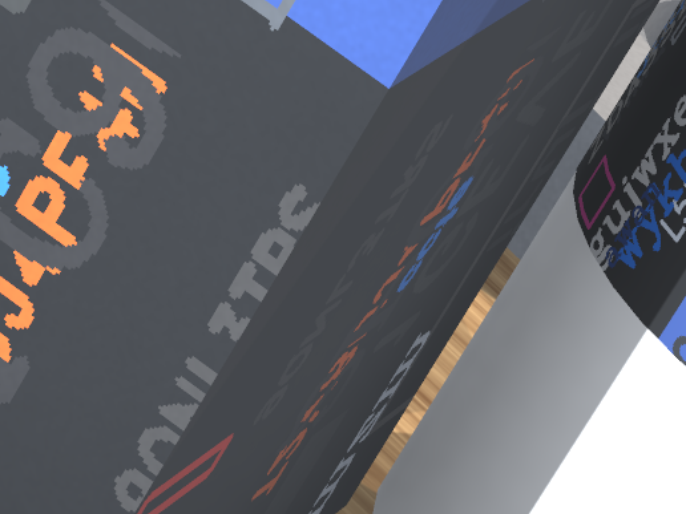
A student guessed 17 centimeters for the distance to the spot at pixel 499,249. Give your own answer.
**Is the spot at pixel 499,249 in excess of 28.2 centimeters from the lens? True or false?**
true

